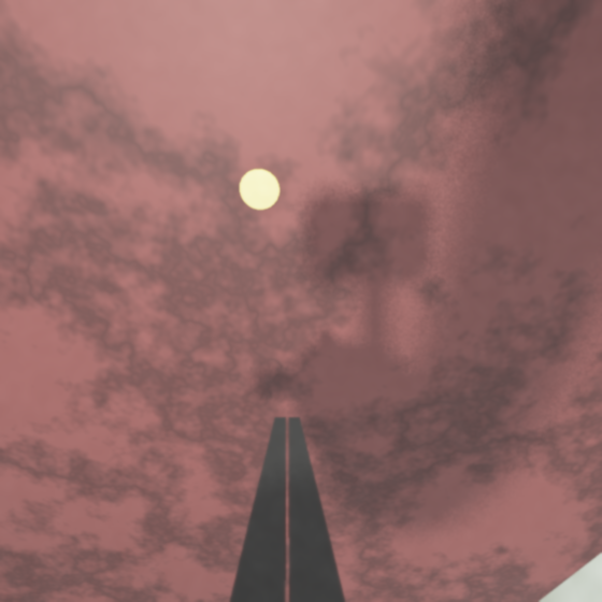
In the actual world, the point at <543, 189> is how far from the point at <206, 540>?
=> 34.8 cm
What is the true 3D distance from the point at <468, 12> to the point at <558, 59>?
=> 4.5 cm
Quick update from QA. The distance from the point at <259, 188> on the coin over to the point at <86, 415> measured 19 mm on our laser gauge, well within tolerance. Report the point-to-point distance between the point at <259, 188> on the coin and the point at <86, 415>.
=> Roughly 19.3 cm. The 19 mm figure must have the wrong number or unit.
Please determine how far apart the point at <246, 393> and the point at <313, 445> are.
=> 6.4 cm
